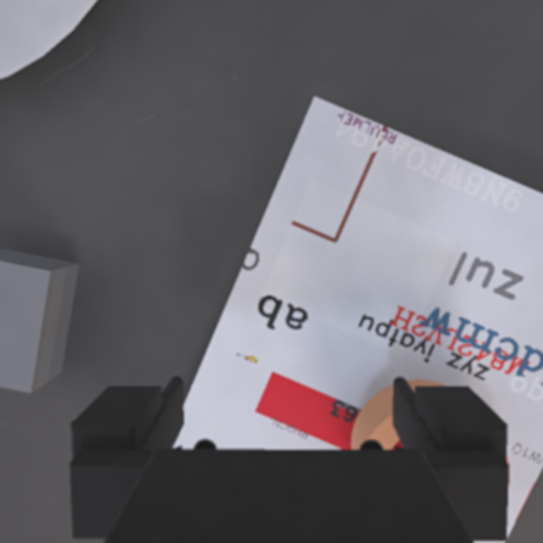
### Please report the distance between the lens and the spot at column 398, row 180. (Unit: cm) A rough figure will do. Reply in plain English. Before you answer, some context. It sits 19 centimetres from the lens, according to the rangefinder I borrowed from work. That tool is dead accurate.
The camera is 19 centimetres from the spot at column 398, row 180.

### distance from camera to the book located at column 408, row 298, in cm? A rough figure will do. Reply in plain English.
Depth: 20 centimetres.

